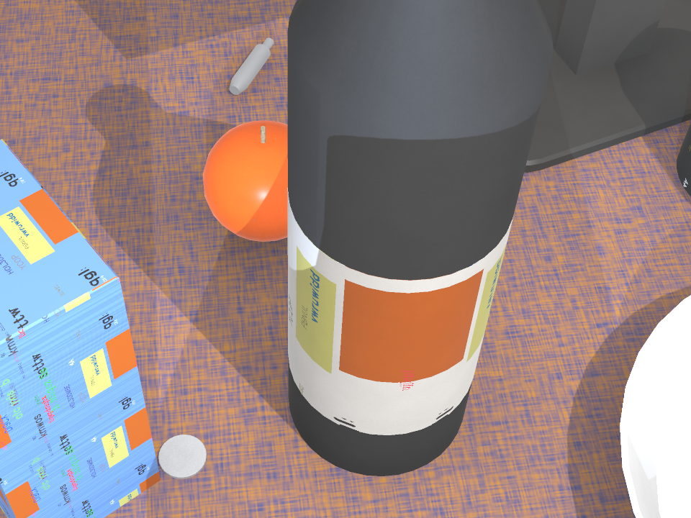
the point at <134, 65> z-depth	68.7 centimeters
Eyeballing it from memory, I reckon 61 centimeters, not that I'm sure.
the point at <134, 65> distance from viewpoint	68.7 centimeters
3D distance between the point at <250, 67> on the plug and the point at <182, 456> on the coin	26.3 centimeters
